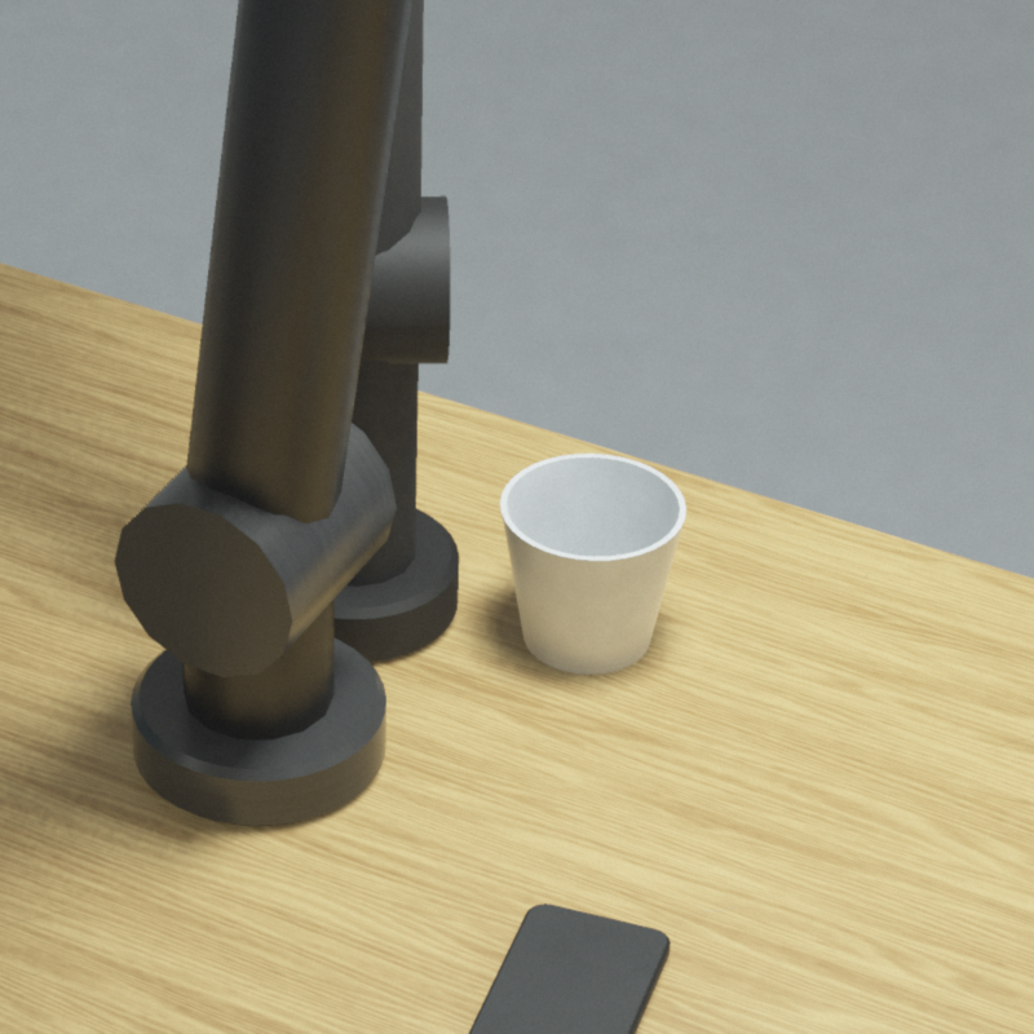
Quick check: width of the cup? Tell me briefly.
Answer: Looks like 0.08 m.
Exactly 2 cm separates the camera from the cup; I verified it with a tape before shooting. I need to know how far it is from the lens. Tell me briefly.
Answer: That 2 cm doesn't fit this picture. I'd estimate 1.98 m.
